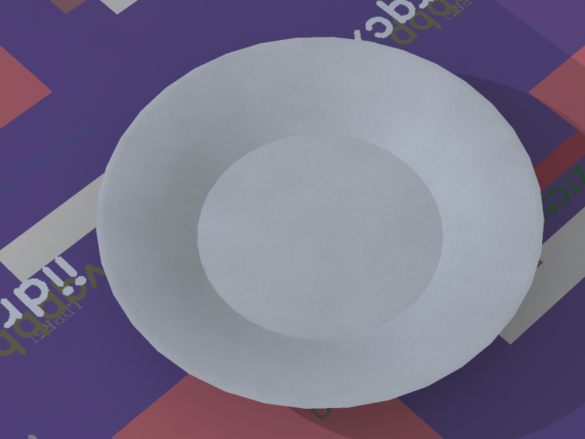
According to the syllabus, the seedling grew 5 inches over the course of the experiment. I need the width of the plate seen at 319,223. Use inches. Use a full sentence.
The physical width of the plate seen at 319,223 comes out to 6 inches.
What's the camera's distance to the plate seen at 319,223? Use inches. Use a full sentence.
The scene depth at the plate seen at 319,223 is 24 inches.
